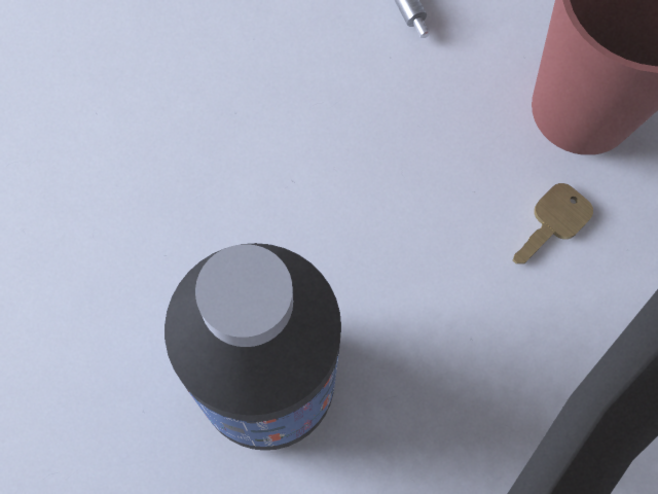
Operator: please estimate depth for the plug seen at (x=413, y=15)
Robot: ~0.469 metres
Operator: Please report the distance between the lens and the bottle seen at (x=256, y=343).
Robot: ~0.278 metres
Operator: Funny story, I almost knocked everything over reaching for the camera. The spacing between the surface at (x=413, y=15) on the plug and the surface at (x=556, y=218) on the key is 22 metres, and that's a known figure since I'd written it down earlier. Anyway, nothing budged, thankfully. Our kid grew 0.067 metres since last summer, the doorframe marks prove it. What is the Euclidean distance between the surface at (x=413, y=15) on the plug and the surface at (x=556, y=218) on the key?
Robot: About 0.131 metres, going by the photo. Is 22 metres a typo?
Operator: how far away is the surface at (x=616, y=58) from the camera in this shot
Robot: ~0.359 metres
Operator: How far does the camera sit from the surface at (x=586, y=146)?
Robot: ~0.444 metres
